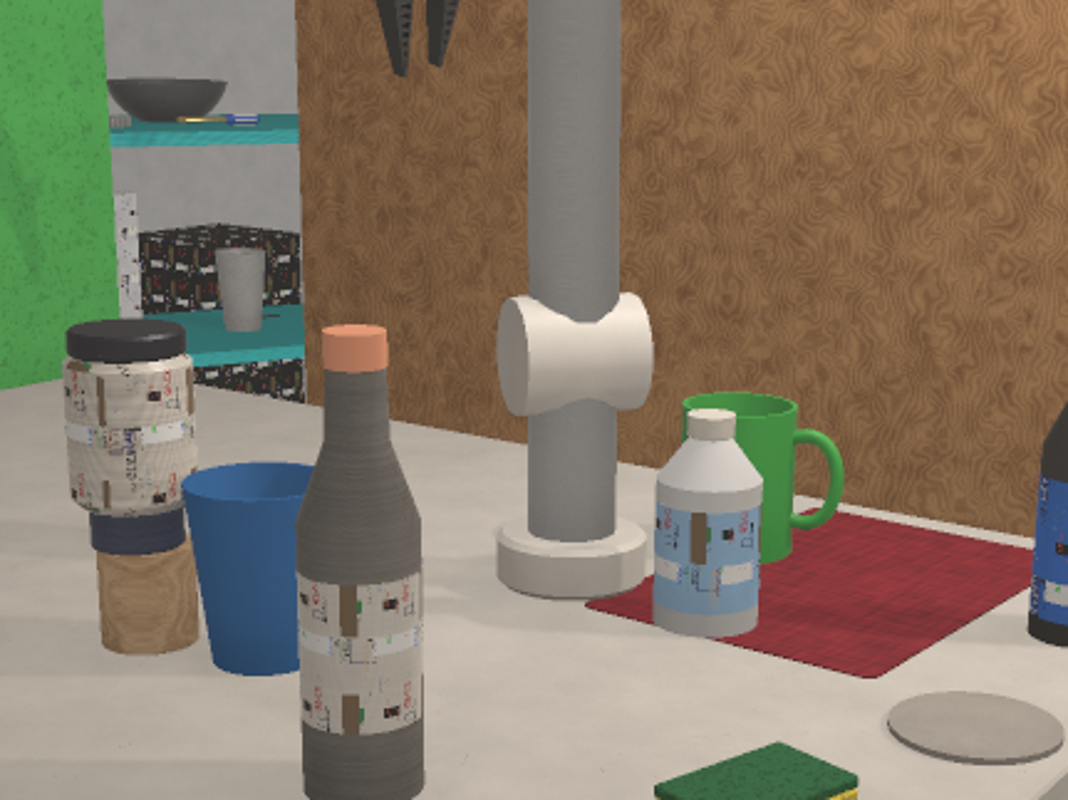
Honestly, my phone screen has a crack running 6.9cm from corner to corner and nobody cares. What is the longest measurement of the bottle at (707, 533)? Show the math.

Depth ~ 111.6 cm
Edge pixels: (705, 635), (710, 409)
Size in the image = sqrt((710 - 705)**2 + (635 - 409)**2) = 226 px
Focal length ~ 1810 px
Actual size = depth * size in the image / focal length = 111.6 * 226 / 1810 = 13.9 cm
